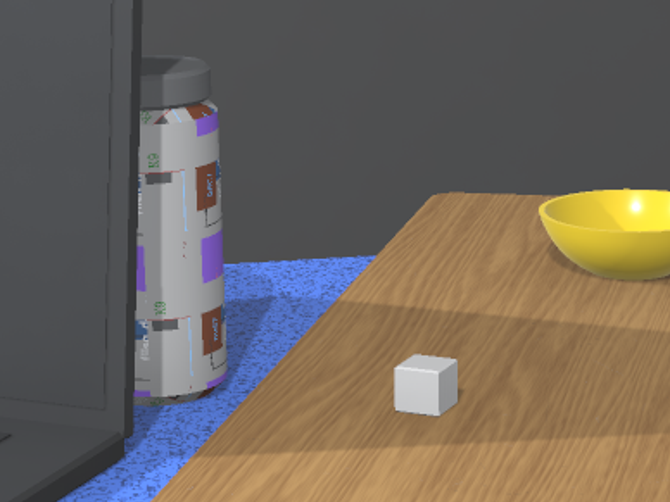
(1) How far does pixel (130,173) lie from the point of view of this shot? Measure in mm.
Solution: 894 mm.
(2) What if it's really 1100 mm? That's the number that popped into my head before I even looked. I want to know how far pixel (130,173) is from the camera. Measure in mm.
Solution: 894 mm.
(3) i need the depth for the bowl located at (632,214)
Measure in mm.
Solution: 1212 mm.
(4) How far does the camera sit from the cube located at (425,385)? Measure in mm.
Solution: 950 mm.
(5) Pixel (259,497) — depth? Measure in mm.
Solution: 863 mm.
